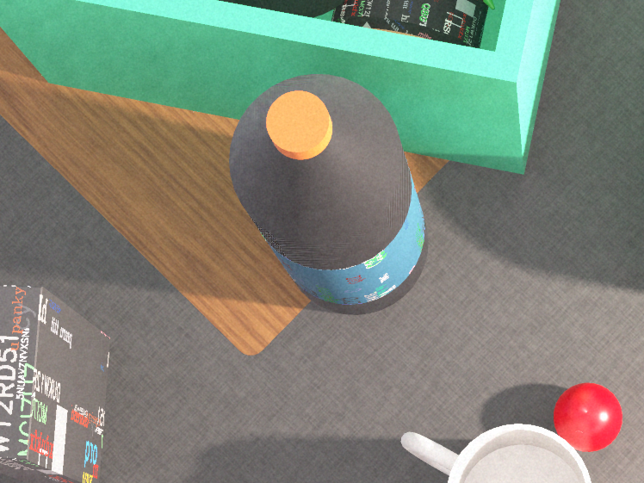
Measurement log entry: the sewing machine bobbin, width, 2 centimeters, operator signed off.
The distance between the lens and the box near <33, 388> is 121 centimeters.
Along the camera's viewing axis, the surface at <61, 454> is 129 centimeters out.
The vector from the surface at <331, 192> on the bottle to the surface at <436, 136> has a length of 22 centimeters.
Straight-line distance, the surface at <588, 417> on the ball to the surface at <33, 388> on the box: 33 centimeters.
